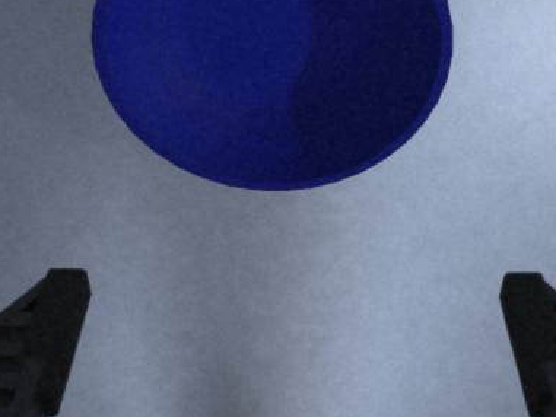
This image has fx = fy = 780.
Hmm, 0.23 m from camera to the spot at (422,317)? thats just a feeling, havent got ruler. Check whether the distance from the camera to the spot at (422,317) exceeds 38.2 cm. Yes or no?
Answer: No.
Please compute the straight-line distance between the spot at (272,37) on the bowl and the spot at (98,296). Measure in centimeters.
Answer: 13.4 cm.
